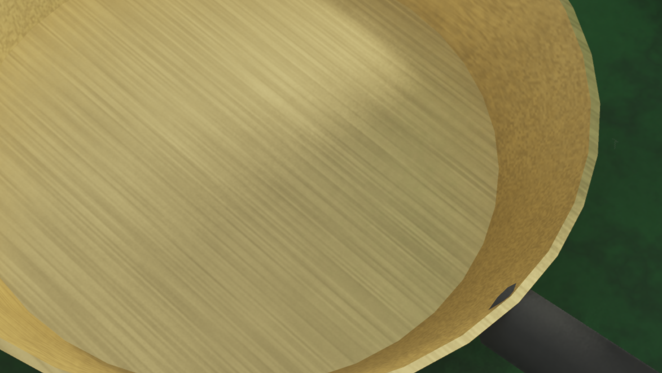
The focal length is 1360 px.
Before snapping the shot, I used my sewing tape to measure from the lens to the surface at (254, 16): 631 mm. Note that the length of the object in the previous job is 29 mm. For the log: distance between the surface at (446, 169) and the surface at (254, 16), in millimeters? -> Straight line: 119 mm.
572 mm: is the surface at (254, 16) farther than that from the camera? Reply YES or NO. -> YES
